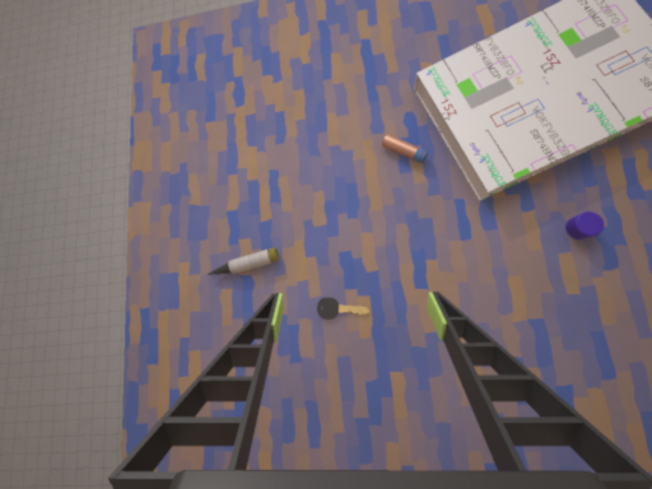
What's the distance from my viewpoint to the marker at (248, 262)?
Roughly 0.364 metres.
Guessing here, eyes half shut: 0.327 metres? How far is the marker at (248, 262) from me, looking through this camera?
Close to 0.364 metres.
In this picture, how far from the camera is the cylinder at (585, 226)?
The depth is 0.313 metres.
